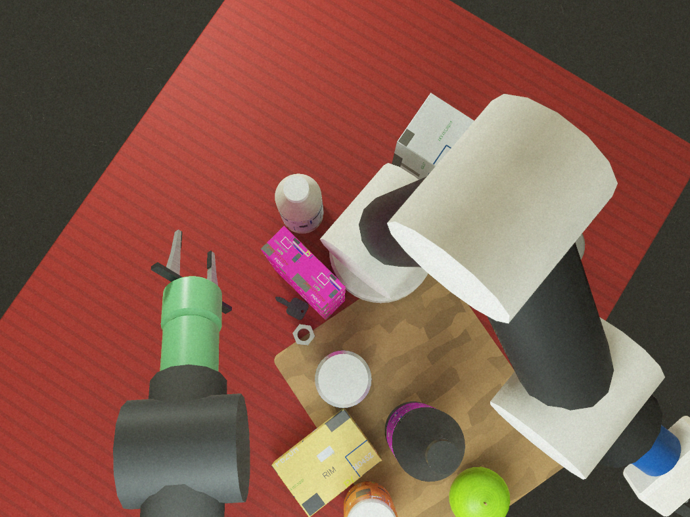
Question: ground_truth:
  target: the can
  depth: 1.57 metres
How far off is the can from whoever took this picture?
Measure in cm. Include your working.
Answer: Depth ≈ 157.0 cm (as stated)
Answer: 157.0 cm
